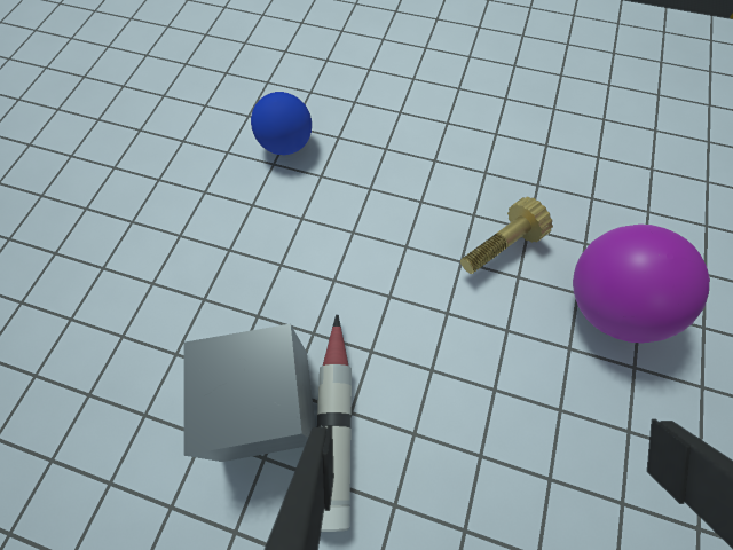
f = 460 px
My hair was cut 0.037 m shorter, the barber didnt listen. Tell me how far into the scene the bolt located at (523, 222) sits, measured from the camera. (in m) The camera is 0.288 m from the bolt located at (523, 222).
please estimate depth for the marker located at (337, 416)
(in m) Around 0.244 m.
